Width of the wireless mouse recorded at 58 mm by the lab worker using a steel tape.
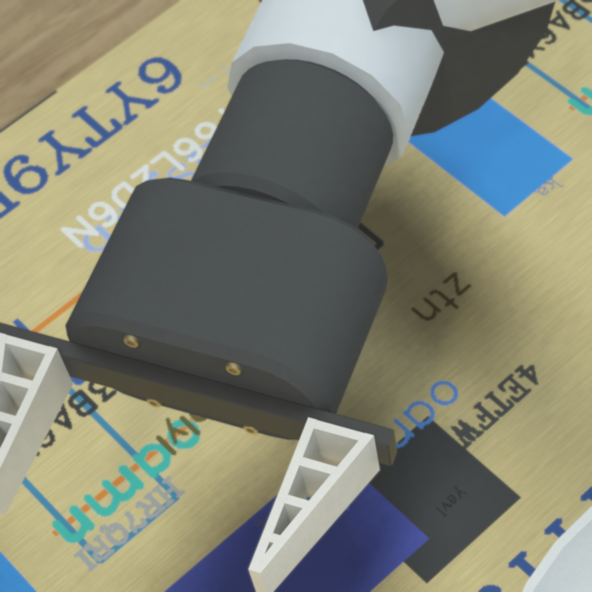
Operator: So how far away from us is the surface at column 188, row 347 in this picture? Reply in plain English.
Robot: Around 524 mm.
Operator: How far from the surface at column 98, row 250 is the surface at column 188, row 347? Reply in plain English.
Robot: It comes to 192 mm.
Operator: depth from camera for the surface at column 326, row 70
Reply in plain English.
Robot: It's about 570 mm away.
